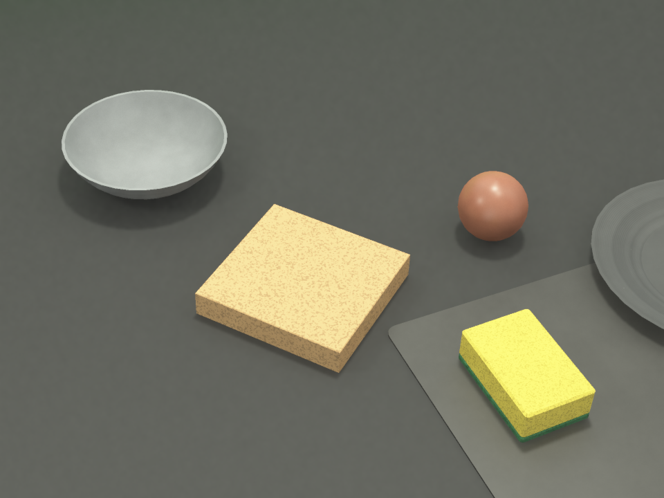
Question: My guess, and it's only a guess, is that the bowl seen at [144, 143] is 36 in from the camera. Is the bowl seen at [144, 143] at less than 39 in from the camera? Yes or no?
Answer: No

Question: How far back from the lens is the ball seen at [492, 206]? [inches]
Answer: 43 in

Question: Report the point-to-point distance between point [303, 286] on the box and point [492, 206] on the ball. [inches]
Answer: 8 in

